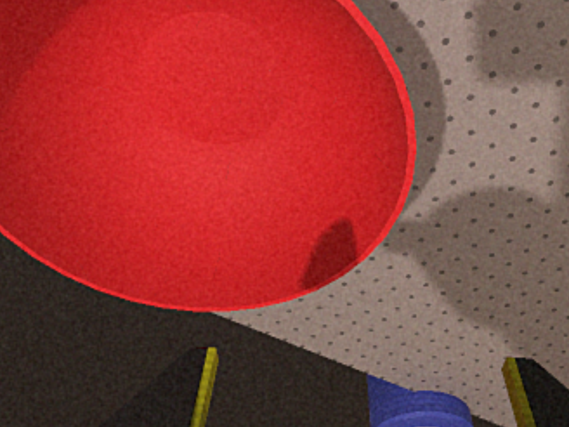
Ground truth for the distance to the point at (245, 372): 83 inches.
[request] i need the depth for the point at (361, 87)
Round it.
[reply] 8 inches
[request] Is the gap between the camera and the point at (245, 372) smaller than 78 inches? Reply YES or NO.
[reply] NO
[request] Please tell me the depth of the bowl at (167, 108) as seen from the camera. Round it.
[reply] 10 inches
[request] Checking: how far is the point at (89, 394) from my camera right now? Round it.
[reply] 90 inches
